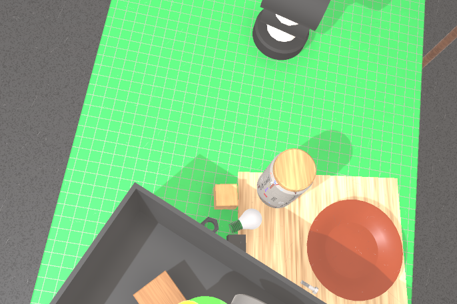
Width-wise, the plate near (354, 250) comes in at 0.16 m.
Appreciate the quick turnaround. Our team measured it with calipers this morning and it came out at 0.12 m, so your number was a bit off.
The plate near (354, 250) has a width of 0.12 m.
